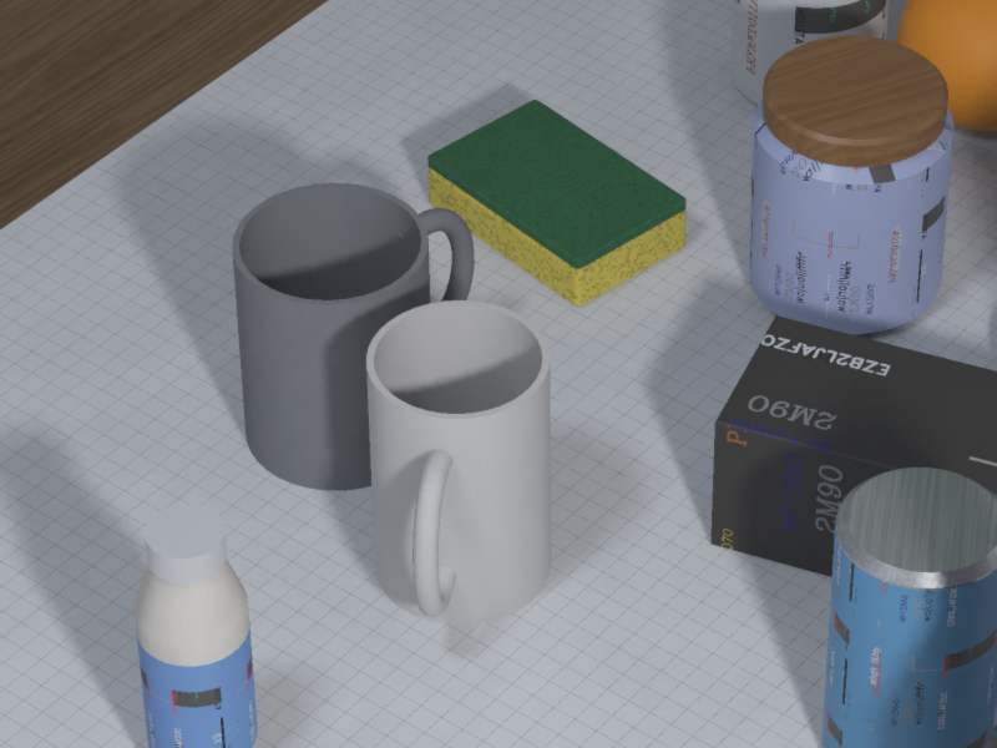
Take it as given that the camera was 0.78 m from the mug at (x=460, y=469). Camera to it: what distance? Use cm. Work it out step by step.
Depth ~ 78.0 cm (as stated)
No estimate is needed, so the answer is 78.0 cm.
